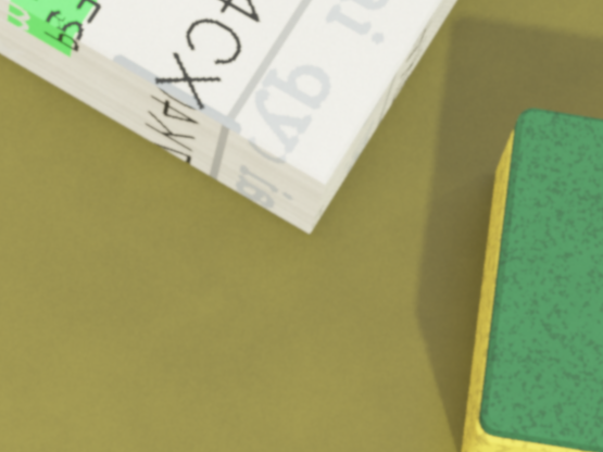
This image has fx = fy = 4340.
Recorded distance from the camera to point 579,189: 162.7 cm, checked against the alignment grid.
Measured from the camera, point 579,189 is 162.7 cm away.
